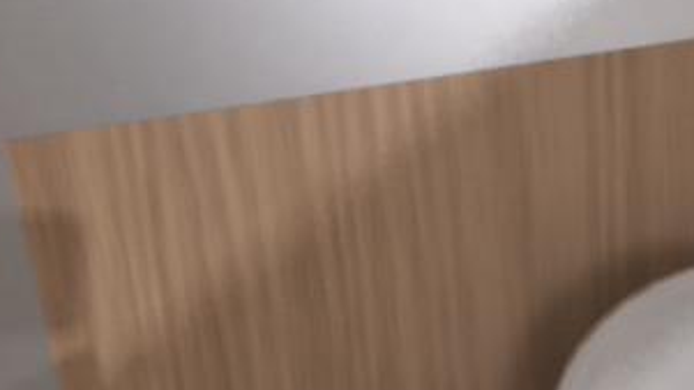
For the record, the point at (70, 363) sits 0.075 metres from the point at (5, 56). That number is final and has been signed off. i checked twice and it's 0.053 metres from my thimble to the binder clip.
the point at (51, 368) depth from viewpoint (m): 0.205
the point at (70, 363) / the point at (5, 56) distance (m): 0.075
